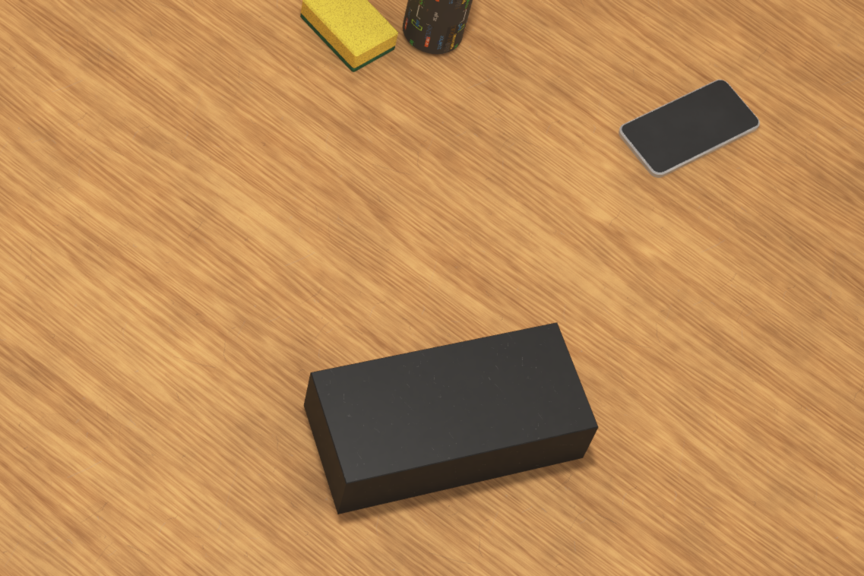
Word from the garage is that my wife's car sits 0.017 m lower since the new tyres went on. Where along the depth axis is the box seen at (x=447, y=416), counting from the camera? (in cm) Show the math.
Real size ≈ 25.1 cm
Edge pixels: (316, 445), (581, 384)
Size in the image = sqrt((581 - 316)^2 + (445 - 384)^2) = 272 px
Focal length ≈ 1820 px
Depth = focal length * real size / size in the image = 1820 * 25.1 / 272 = 167.9 cm
